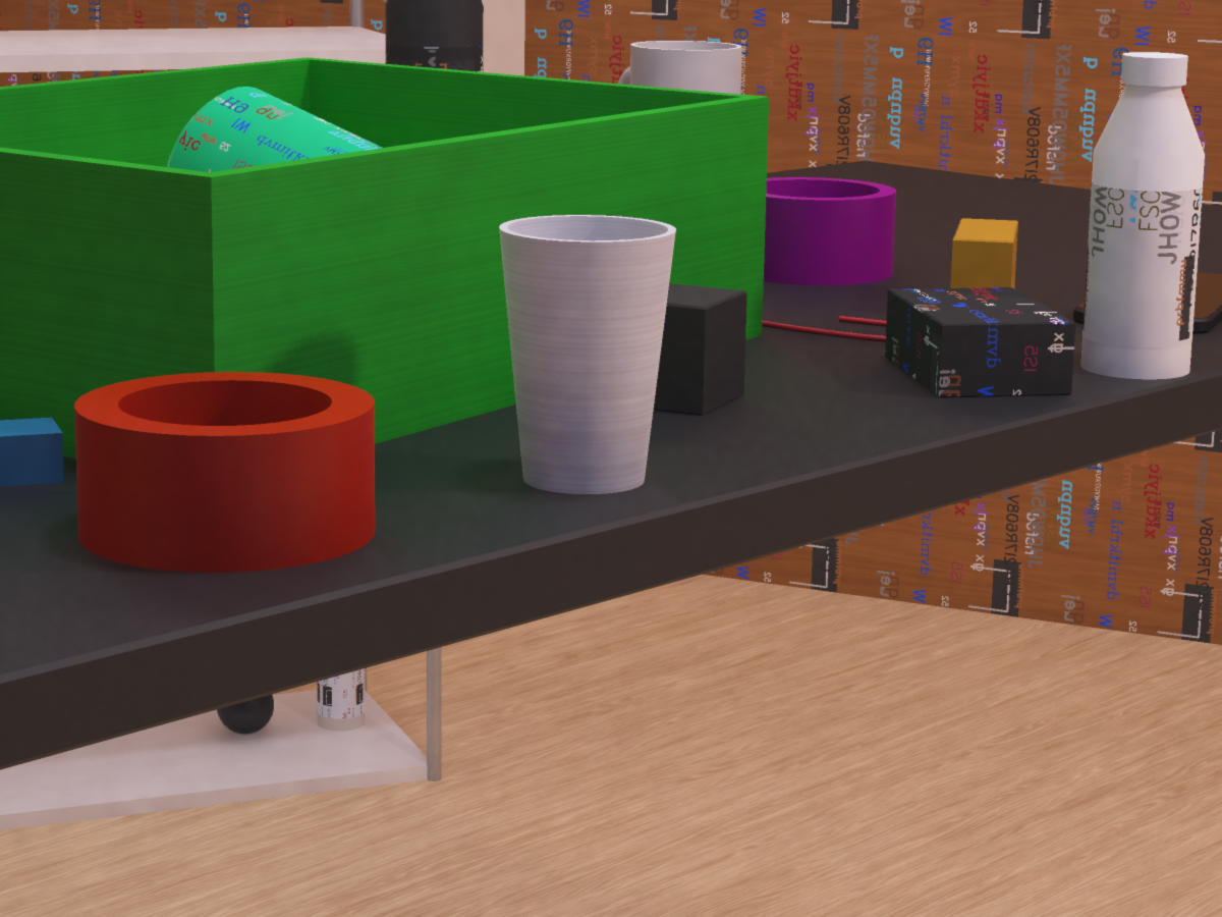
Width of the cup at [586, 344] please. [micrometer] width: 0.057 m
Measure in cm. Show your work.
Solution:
Actual size = 5.7 cm (from the question)
So the width is 5.7 cm.
